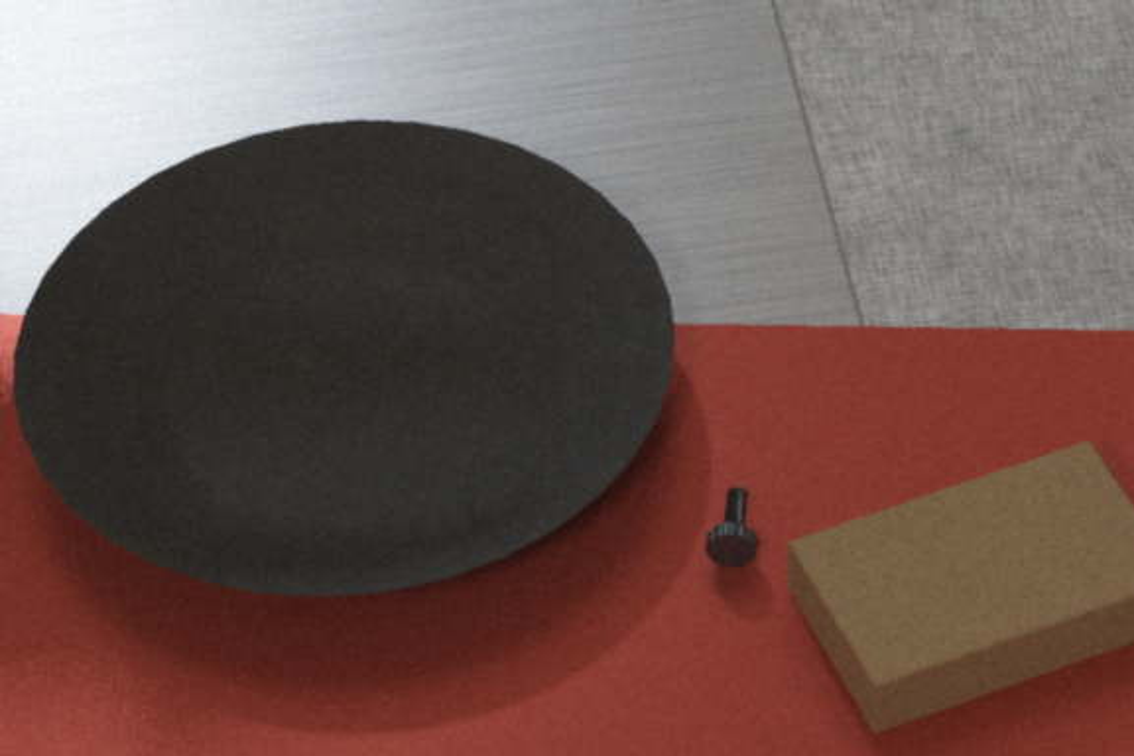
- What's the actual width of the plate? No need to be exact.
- It's about 7 in across.
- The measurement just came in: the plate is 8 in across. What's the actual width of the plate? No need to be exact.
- 8 in, as you mentioned.
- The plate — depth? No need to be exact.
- 52 in from the camera.
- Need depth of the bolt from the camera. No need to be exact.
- The camera is 49 in from the bolt.
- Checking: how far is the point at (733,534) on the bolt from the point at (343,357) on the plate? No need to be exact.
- Straight line: 6 in.
